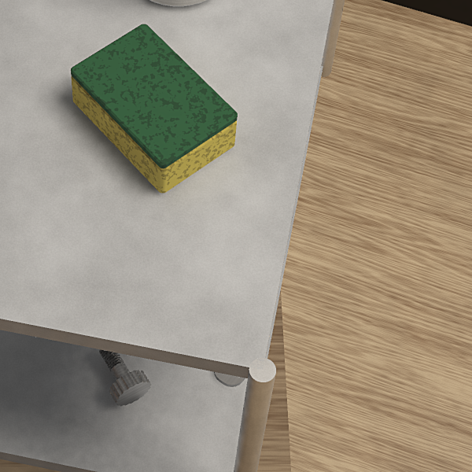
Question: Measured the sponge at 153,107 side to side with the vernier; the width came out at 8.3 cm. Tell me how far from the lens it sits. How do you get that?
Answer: Actual size = 8.3 cm (from the question)
Opposite edges: (114, 143), (192, 69)
Size in pixels = sqrt((192 - 114)^2 + (143 - 69)^2) = 108 px
Focal length: about 1350 px
Distance = focal length * actual size / size in pixels = 1350 * 8.3 / 108 = 103.8 cm
